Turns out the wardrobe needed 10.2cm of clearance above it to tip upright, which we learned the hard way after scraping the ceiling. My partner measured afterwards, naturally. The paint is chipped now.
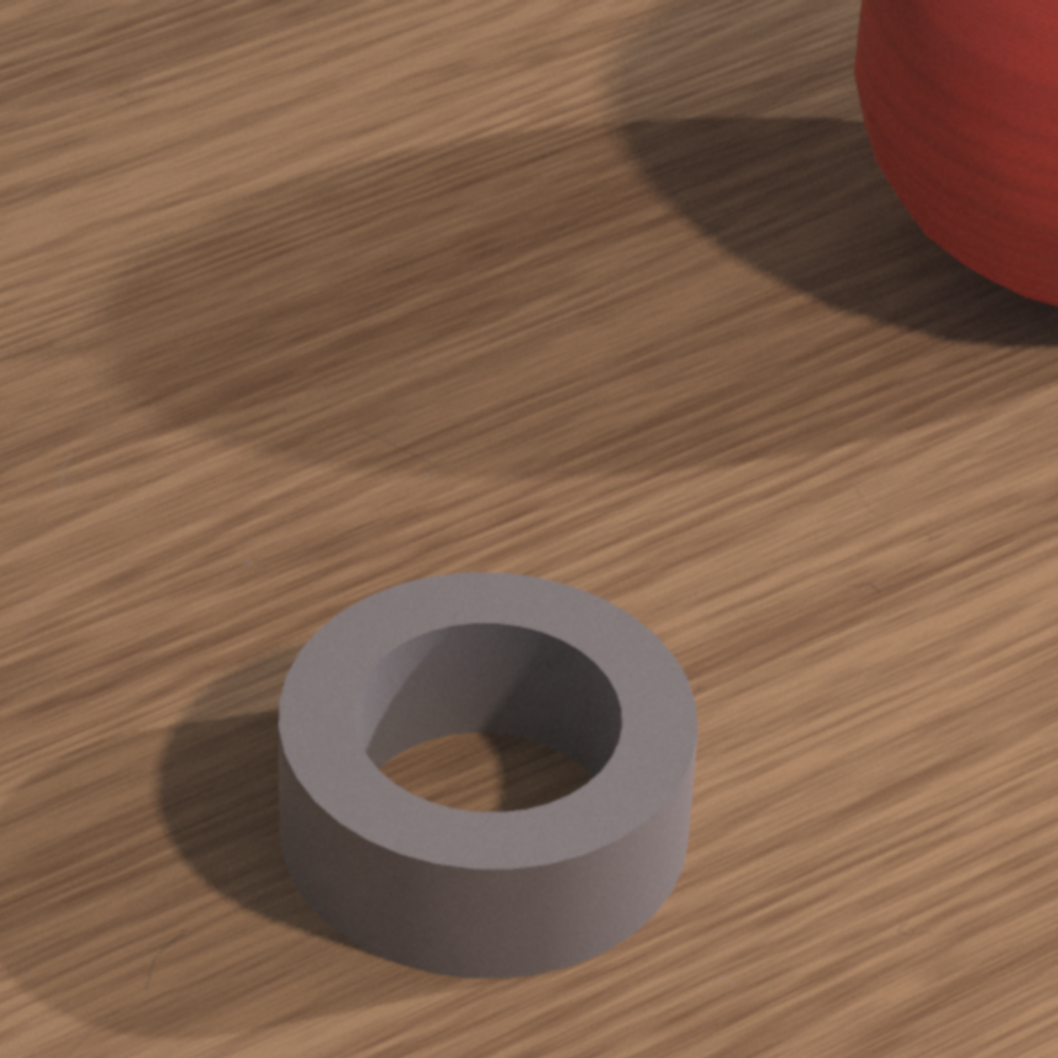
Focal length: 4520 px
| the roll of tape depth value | 52.2cm |
